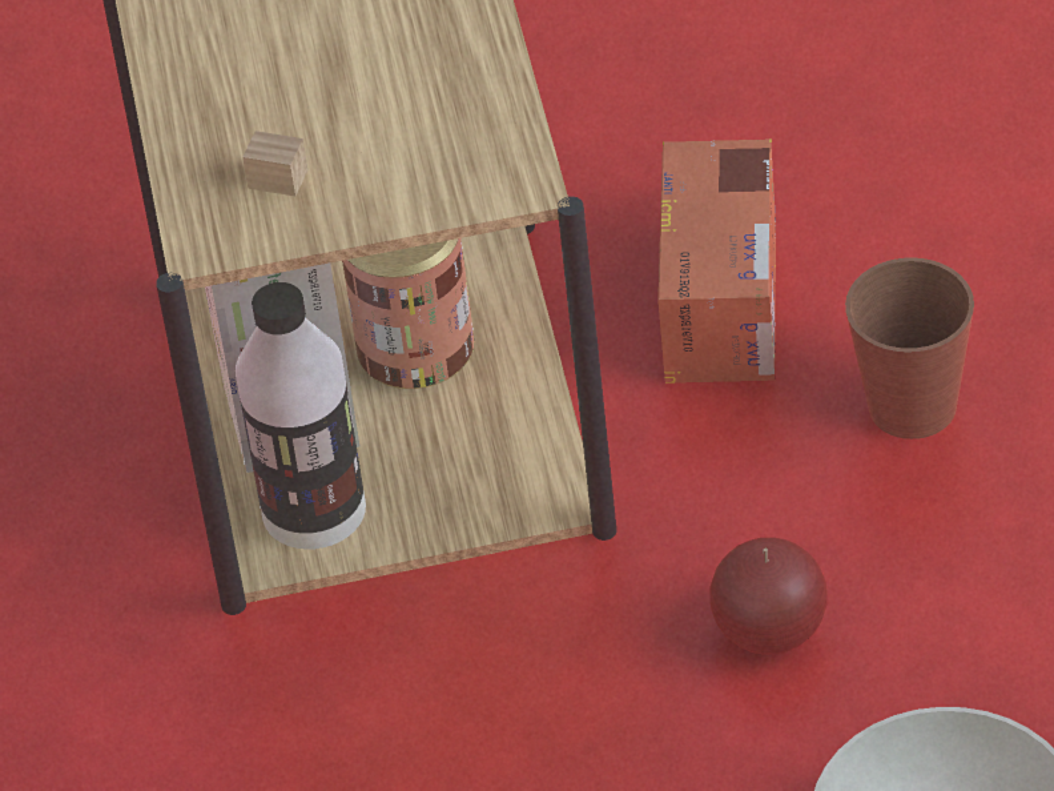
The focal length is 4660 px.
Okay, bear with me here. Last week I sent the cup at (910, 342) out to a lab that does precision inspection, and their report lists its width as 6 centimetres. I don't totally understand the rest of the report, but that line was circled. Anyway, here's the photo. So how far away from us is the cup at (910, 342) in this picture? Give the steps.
Physical span = 6.0 cm (given)
Edges: (851, 338), (964, 356)
Span in pixels = sqrt((964 - 851)**2 + (356 - 338)**2) = 114 px
Depth = focal length * physical span / span in pixels = 4660 * 6.0 / 114 = 245.3 cm
